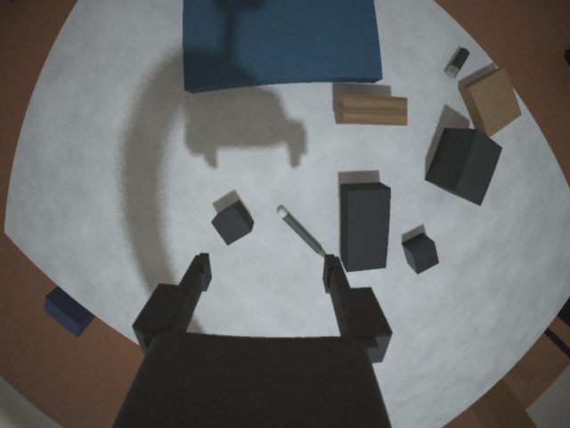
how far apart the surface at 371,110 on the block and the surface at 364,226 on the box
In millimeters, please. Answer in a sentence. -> Going straight from the surface at 371,110 on the block to the surface at 364,226 on the box covers 128 mm.
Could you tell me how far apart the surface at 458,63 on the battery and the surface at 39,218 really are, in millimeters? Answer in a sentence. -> As the crow flies, the surface at 458,63 on the battery to the surface at 39,218 is 678 mm.
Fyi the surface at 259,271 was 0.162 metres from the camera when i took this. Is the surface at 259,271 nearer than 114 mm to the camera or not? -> No
